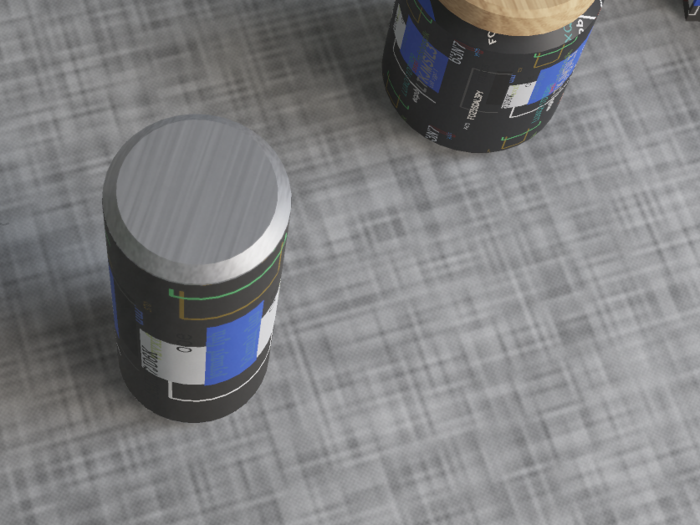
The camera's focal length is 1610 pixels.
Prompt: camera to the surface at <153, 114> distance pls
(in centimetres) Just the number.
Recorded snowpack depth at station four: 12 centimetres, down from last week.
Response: 60.7

